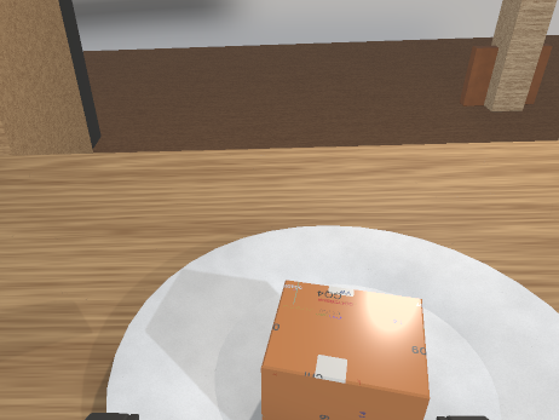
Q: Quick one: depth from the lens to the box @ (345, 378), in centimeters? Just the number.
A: 18.1
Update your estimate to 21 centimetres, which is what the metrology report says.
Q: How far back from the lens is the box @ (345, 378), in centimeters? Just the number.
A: 21
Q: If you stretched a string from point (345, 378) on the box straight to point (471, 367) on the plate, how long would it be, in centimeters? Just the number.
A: 13.1
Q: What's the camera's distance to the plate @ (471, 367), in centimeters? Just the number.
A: 30.1
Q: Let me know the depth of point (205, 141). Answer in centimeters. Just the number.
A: 305.8
